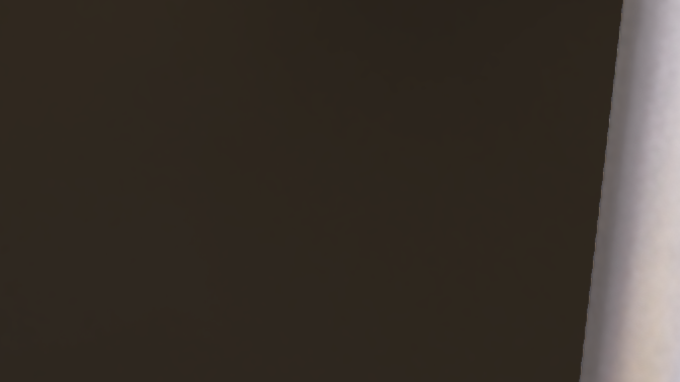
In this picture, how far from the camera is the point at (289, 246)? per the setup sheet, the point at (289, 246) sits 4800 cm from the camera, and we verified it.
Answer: About 381 cm, going by the photo. Is 4800 cm a typo?
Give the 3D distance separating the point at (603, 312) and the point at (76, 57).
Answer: 264 cm.
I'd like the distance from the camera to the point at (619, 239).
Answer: 153 cm.
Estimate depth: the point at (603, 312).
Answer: 156 cm.
